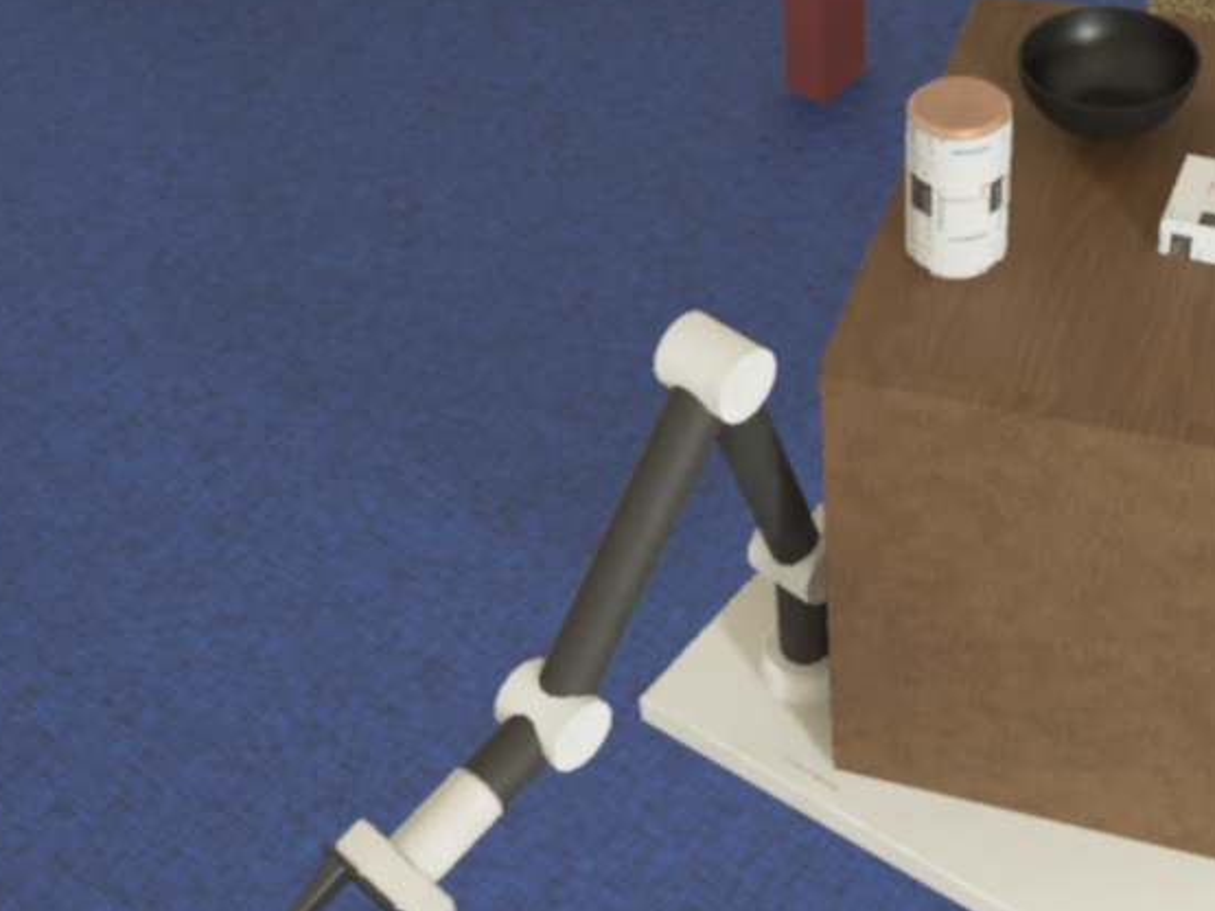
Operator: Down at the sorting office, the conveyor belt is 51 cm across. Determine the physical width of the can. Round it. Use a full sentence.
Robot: The physical width of the can comes out to 6 cm.
